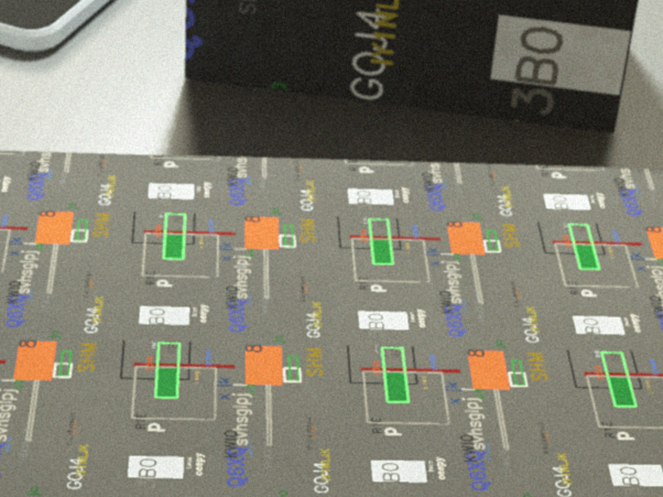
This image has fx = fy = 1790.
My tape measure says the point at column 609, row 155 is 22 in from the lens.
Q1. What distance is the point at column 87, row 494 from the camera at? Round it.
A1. approx. 16 in

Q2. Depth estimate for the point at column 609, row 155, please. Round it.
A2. 22 in

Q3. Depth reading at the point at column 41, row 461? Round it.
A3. approx. 16 in

